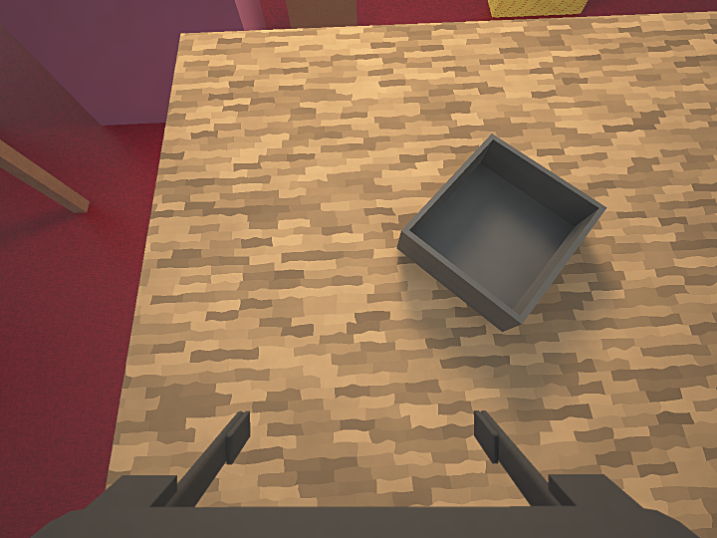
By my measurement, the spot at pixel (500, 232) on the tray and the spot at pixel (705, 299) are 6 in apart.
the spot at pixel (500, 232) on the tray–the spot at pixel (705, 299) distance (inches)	6
